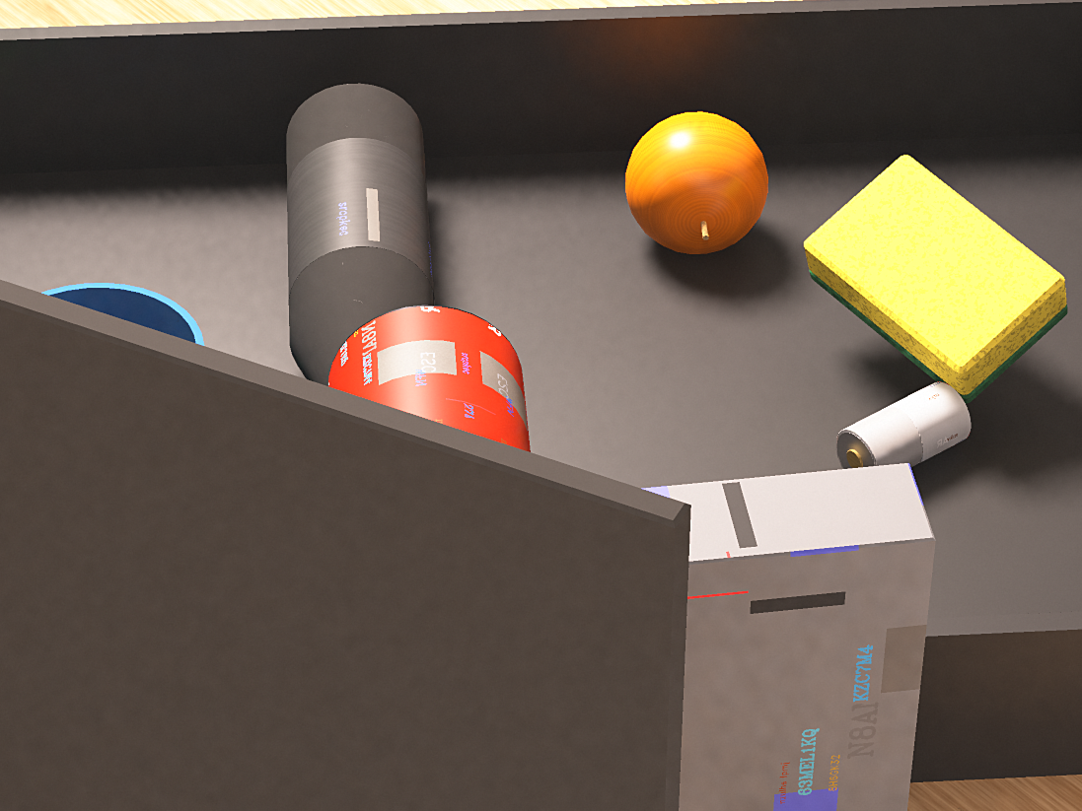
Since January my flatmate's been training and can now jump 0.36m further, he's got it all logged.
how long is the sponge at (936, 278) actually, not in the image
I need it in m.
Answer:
It comes to about 0.1m.
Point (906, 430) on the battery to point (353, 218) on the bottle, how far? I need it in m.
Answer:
It comes to 0.24m.
